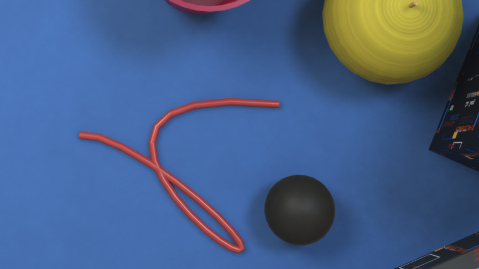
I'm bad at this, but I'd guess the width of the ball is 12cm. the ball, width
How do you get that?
Depth ≈ 53.8 cm
Endpoints: (264, 210), (334, 210)
Size in pixels = 334 − 264 = 70 px
Focal length ≈ 900 px
Actual size = depth × size in pixels / focal length = 53.8 × 70 / 900 = 4.2 cm
